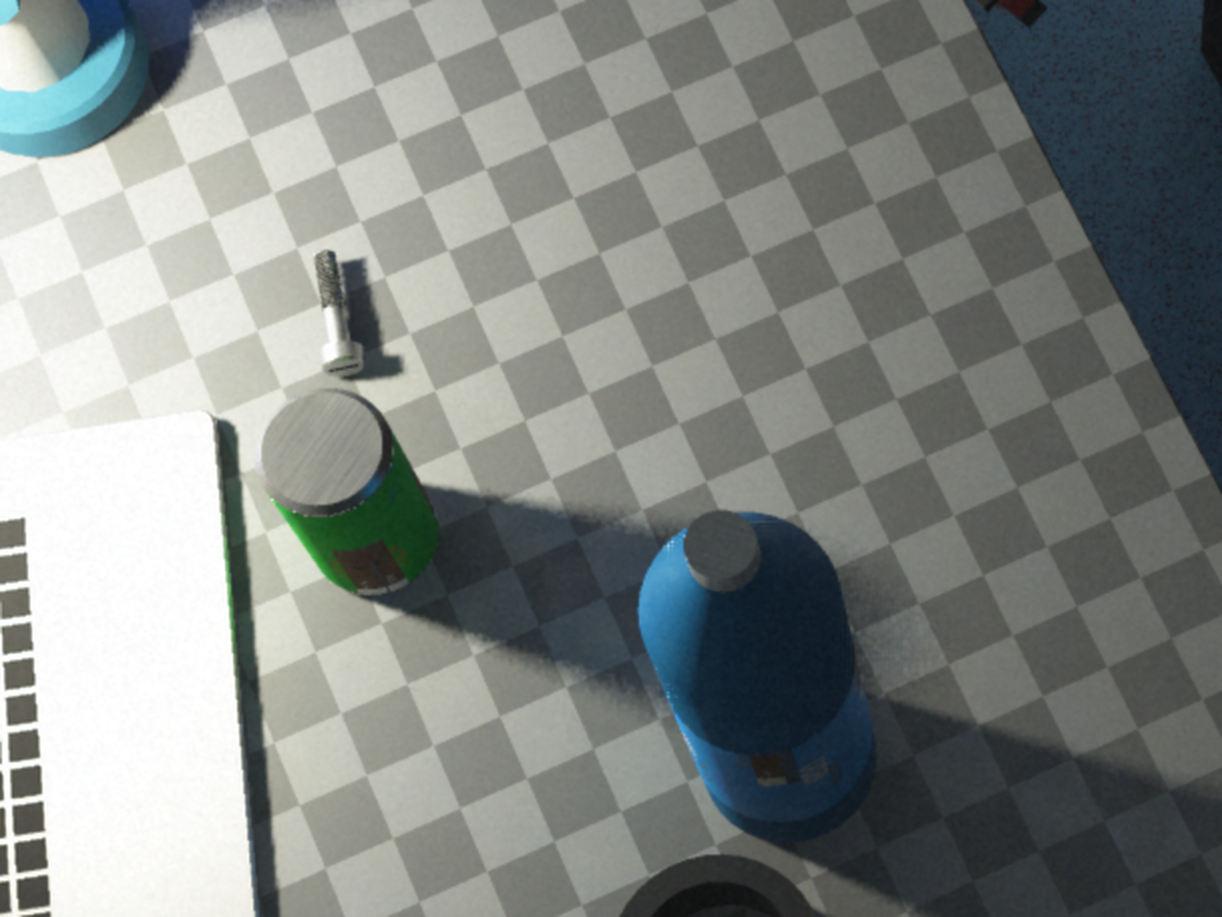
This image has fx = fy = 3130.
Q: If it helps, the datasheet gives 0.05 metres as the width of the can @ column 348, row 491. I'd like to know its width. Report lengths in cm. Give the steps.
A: Physical size ≈ 5.0 cm (from the question)
So the width is 5.0 cm.
